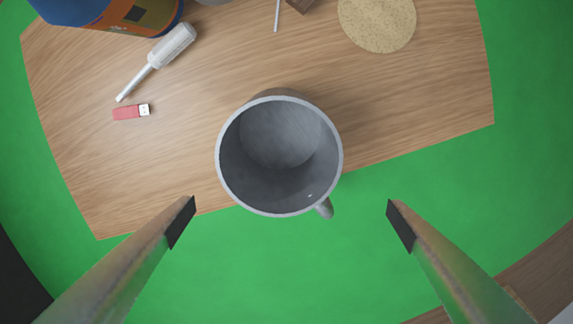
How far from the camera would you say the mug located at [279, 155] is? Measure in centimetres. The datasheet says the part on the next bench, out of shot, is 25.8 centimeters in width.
28.1
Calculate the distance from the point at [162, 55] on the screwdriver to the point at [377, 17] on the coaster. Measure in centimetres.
21.8
